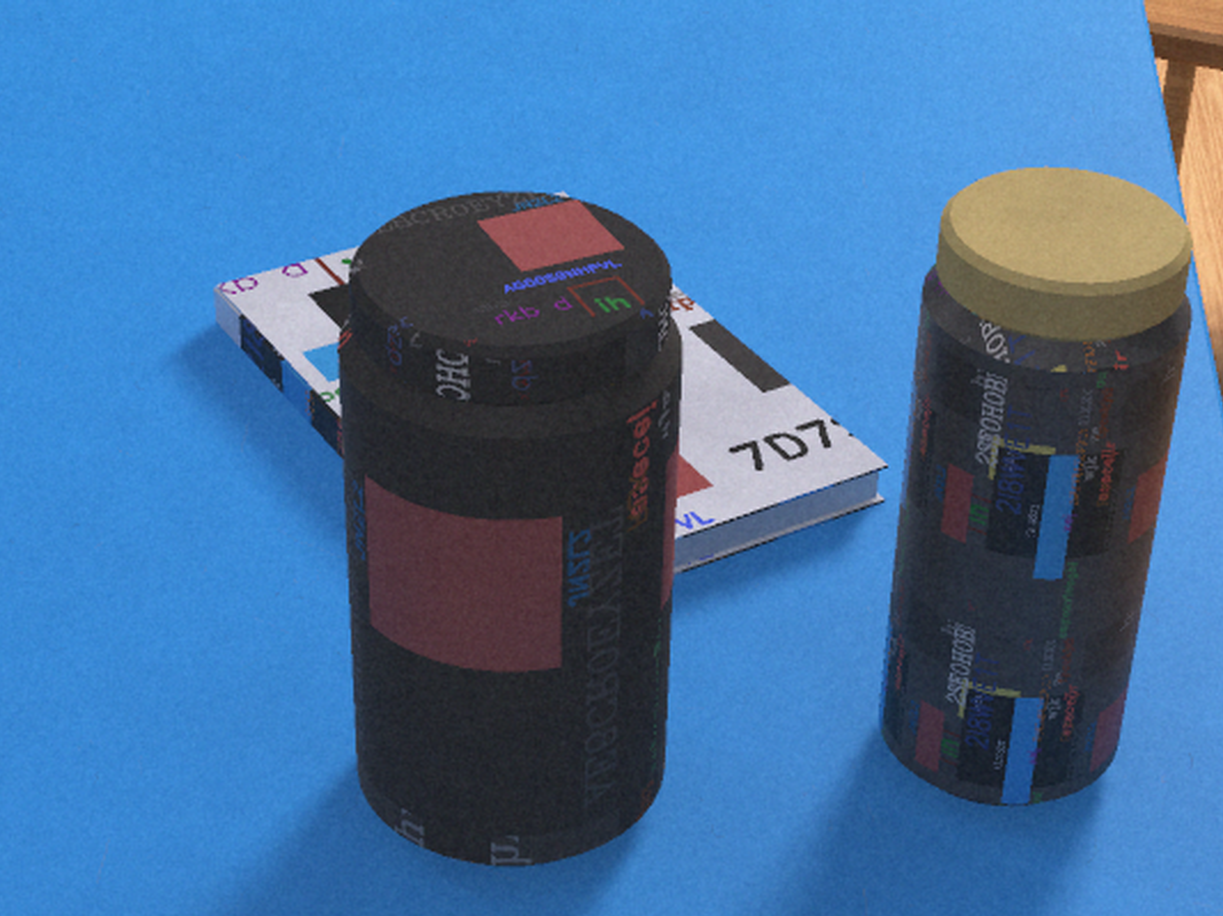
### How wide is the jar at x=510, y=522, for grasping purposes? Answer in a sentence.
That'd be about 2.9 inches.

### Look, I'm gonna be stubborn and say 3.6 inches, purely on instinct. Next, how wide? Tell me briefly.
The jar at x=510, y=522: about 2.9 inches.

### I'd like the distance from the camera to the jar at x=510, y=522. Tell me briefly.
Close to 22.8 inches.

